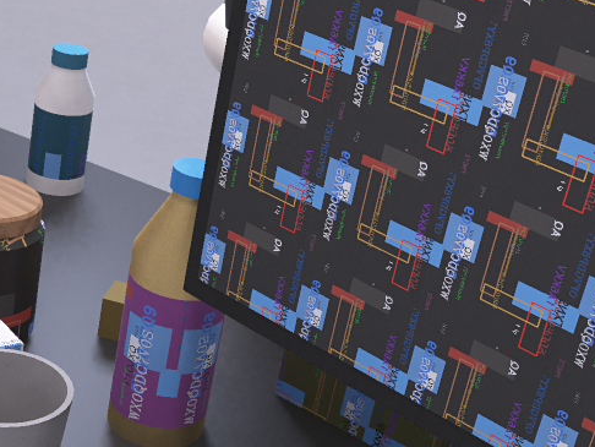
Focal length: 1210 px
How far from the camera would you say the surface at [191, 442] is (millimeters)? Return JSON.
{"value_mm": 742}
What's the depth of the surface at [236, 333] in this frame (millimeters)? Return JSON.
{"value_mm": 879}
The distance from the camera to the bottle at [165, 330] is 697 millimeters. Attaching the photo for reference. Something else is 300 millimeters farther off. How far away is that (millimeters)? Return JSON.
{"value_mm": 997}
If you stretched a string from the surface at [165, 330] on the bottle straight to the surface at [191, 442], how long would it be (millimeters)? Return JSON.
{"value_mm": 87}
